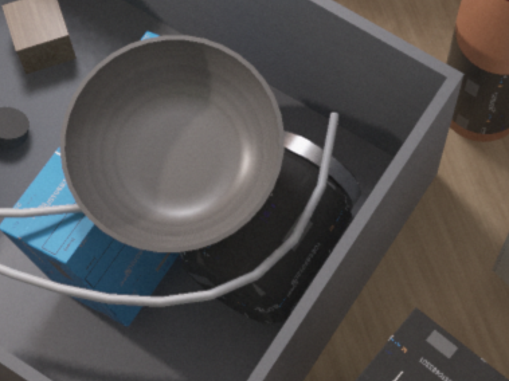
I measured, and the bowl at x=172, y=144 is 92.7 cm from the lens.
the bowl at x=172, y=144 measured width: 14.7 cm.
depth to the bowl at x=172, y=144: 92.7 cm.
